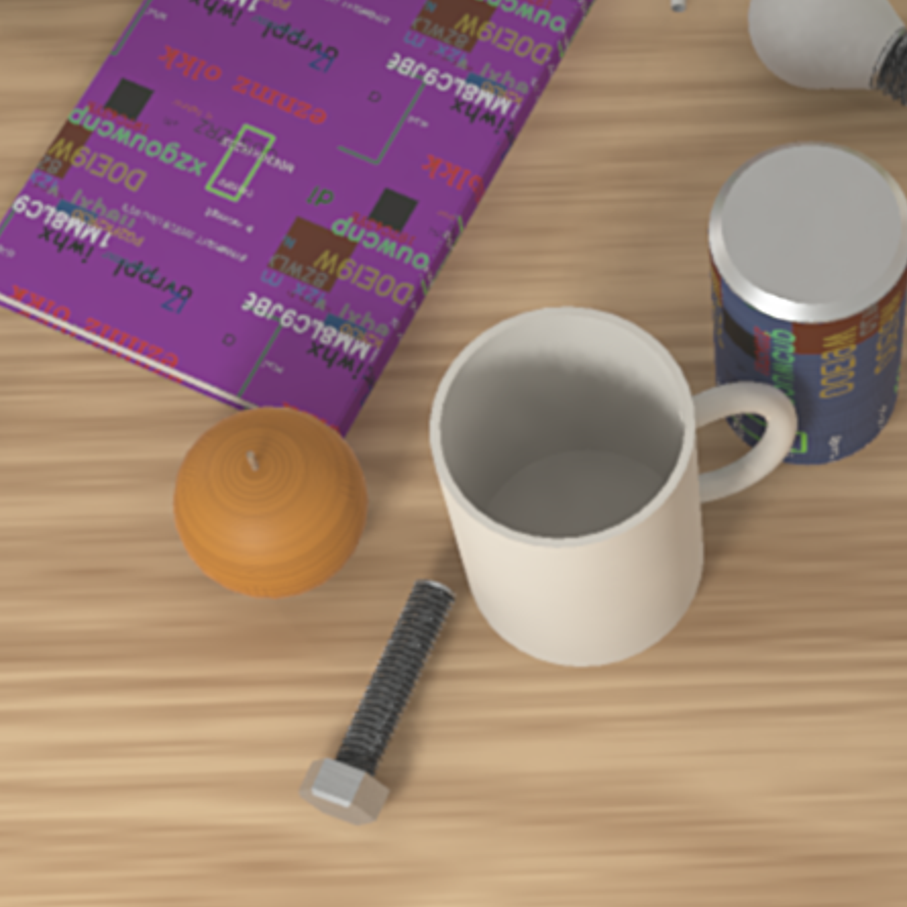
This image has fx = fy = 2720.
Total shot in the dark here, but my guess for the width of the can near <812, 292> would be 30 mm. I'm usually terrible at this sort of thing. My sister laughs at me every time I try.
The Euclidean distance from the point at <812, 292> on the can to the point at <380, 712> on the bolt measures 208 mm.
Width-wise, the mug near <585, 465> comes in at 104 mm.
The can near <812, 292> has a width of 63 mm.
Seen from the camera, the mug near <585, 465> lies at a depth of 971 mm.
